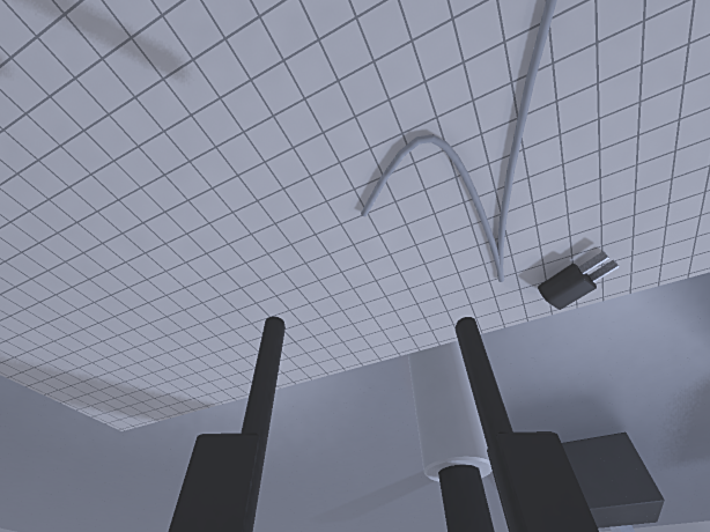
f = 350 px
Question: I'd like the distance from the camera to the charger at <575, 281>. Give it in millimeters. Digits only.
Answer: 235

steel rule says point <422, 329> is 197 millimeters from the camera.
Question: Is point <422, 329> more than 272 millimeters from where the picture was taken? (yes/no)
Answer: no

